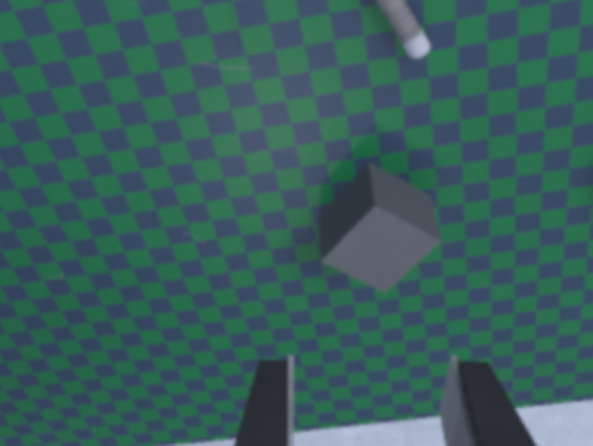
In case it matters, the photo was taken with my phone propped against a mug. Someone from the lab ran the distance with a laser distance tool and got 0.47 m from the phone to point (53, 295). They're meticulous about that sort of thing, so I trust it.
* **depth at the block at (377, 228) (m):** 0.383
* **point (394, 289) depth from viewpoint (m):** 0.471
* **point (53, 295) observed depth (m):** 0.47
